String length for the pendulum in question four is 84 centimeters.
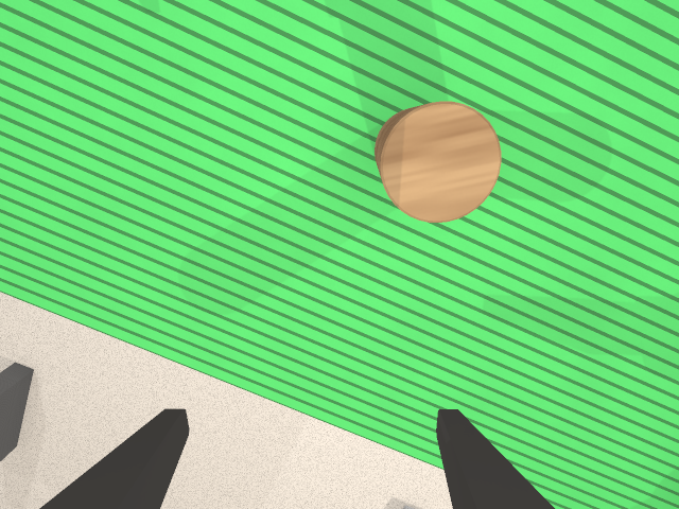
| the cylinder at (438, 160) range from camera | 13 centimeters. |
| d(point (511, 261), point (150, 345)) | 21 centimeters. |
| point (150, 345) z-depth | 24 centimeters. |
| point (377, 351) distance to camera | 24 centimeters. |
